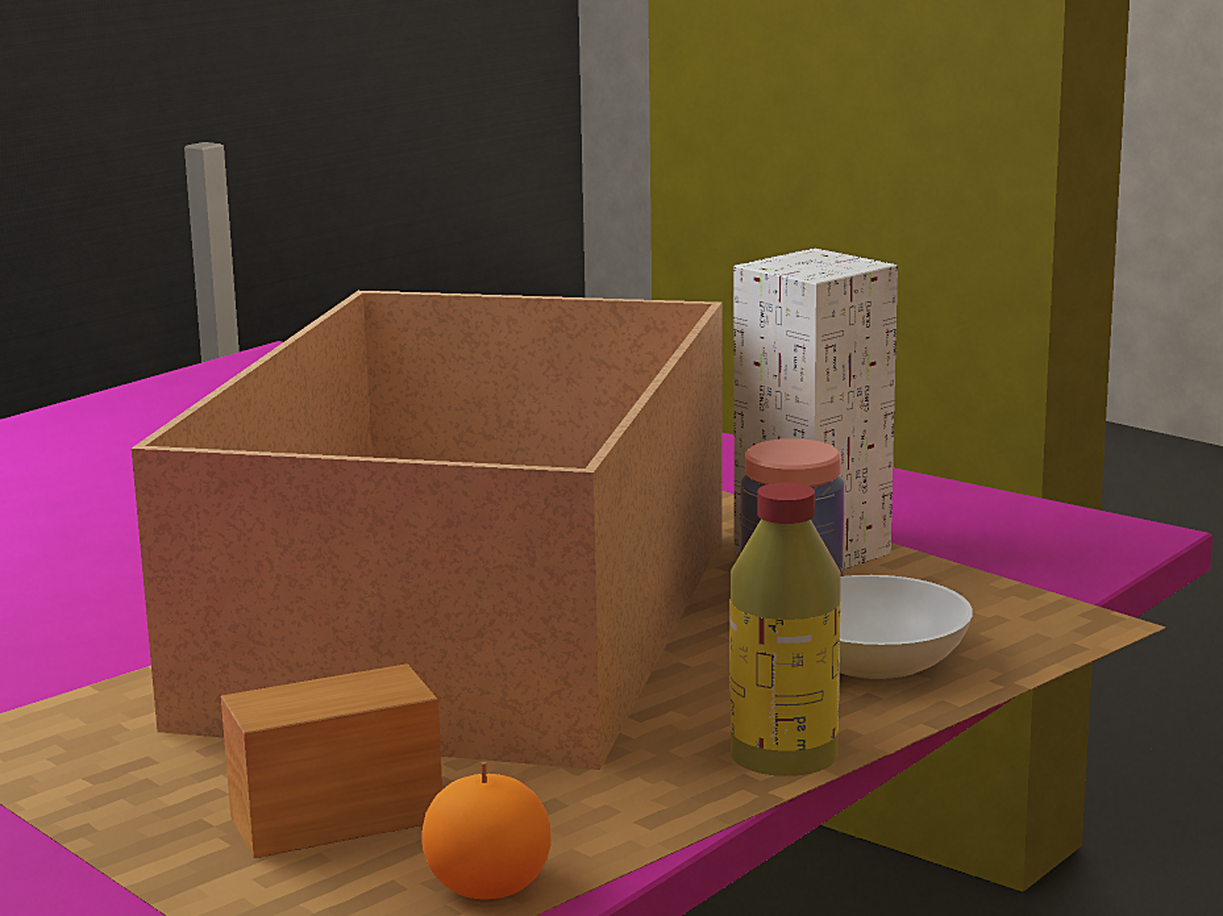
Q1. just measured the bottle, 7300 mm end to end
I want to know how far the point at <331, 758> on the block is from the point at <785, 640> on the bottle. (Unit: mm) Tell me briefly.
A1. It's about 246 mm.

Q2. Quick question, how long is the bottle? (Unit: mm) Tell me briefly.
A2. About 158 mm, going by the photo. Is 7300 mm a typo?

